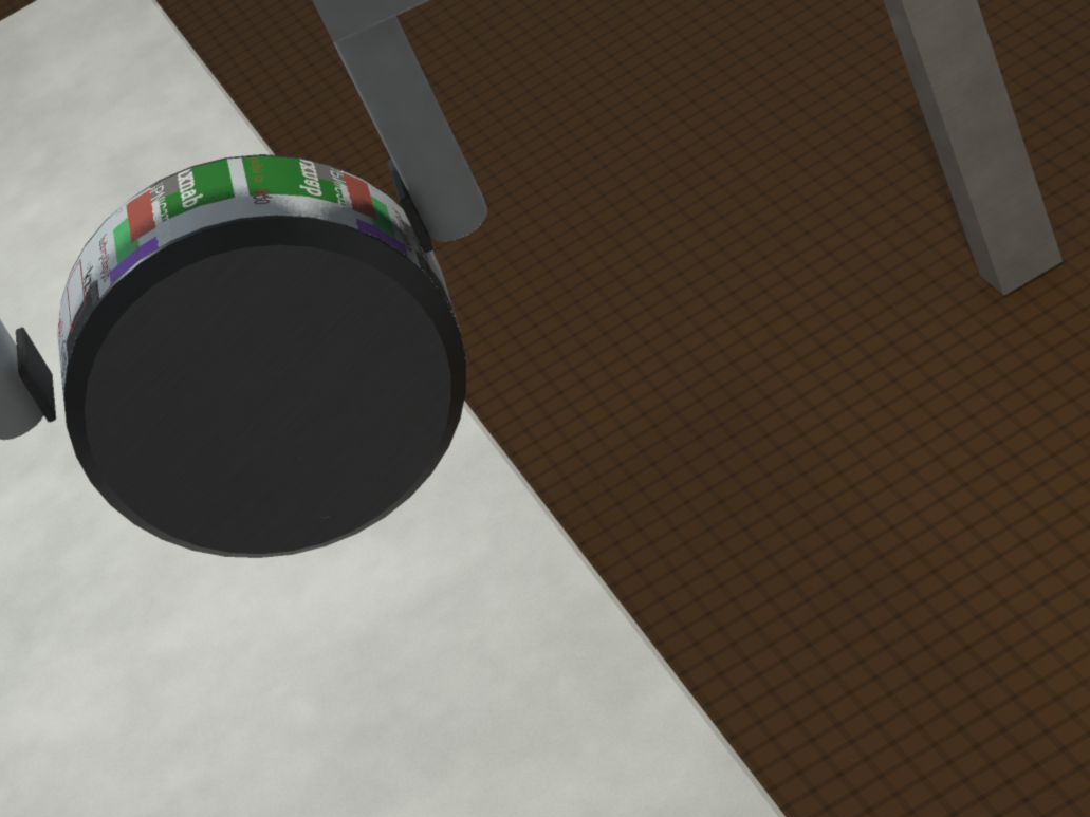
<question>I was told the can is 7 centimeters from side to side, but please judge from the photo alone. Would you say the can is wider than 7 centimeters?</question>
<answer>Yes.</answer>
